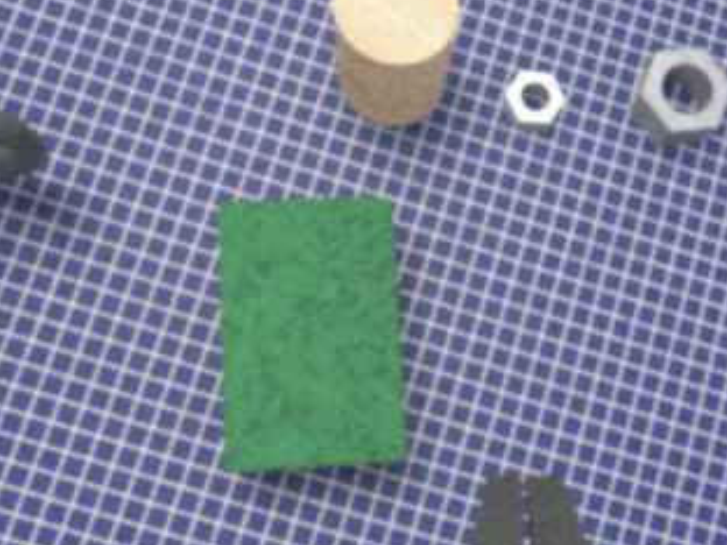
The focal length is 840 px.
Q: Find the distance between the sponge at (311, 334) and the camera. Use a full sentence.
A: The distance from the camera to the sponge at (311, 334) is 11 inches.
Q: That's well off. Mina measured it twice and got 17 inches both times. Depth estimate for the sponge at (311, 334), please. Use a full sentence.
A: The camera sees the sponge at (311, 334) at a depth of 17 inches.
